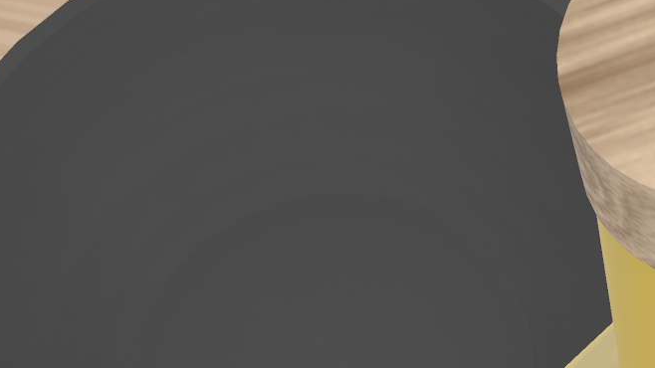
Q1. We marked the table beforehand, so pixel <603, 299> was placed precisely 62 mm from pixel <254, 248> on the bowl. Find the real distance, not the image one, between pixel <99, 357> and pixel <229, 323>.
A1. In the real scene, pixel <99, 357> and pixel <229, 323> are separated by 22 mm, point to point.

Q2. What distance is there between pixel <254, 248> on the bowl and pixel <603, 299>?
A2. Straight-line distance, pixel <254, 248> on the bowl to pixel <603, 299>: 62 mm.

